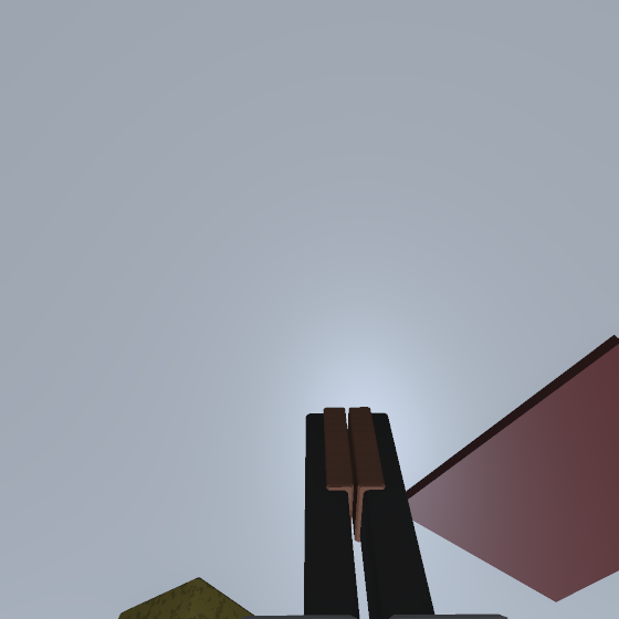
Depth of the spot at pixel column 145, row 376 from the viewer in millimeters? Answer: about 144mm
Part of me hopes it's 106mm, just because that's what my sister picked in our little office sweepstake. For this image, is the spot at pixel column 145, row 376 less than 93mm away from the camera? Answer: no
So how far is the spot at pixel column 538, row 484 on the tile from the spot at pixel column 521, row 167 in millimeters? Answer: about 118mm
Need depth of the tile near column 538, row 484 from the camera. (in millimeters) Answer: about 157mm
